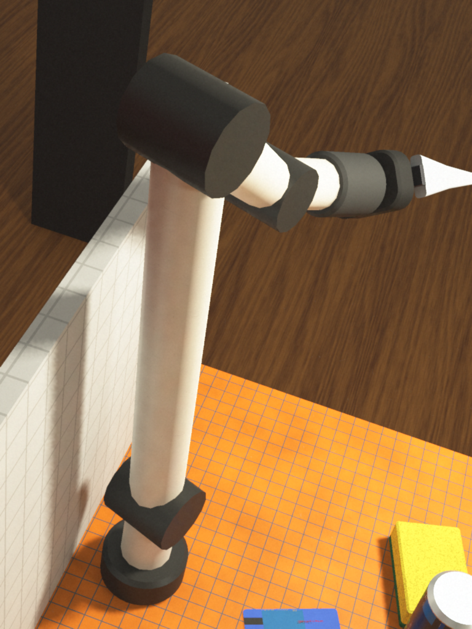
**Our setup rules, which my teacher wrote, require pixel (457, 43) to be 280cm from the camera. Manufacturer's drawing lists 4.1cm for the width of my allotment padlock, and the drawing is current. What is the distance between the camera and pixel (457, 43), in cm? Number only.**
335.5

